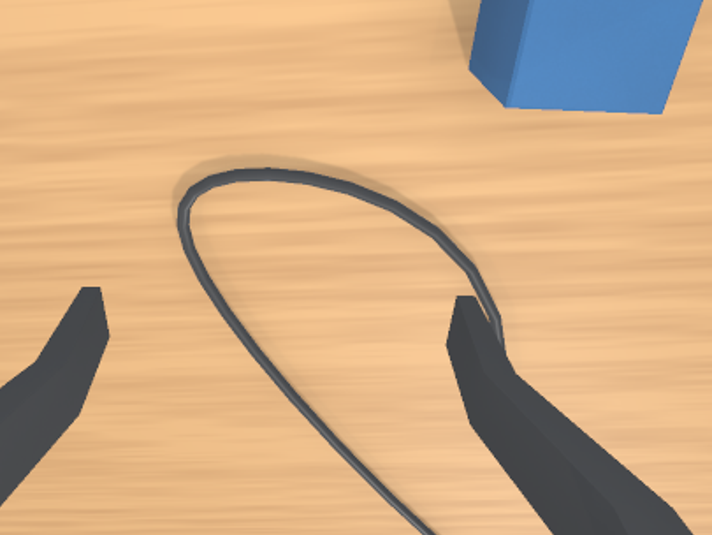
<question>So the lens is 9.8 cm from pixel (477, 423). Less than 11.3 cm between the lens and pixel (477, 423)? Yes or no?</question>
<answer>yes</answer>
